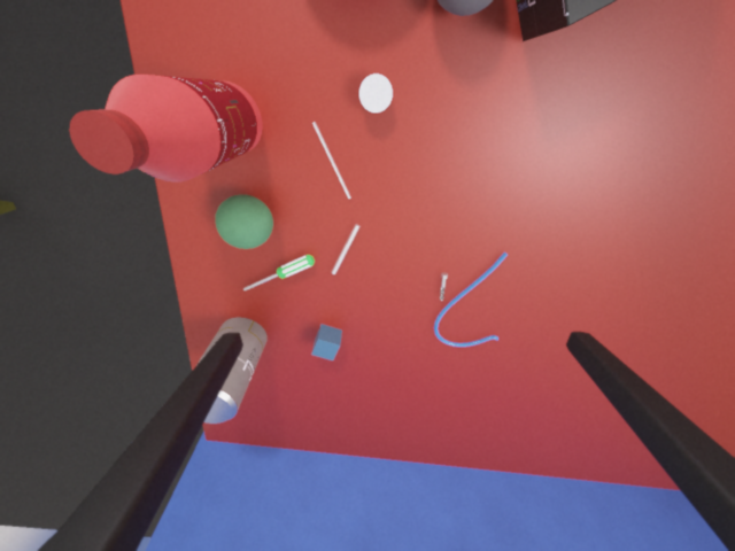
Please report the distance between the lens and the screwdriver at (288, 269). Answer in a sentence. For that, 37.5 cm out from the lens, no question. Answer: The stated value is 37.5 cm.
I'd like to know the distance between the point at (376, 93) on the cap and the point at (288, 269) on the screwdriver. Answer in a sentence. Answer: It comes to 21.7 cm.
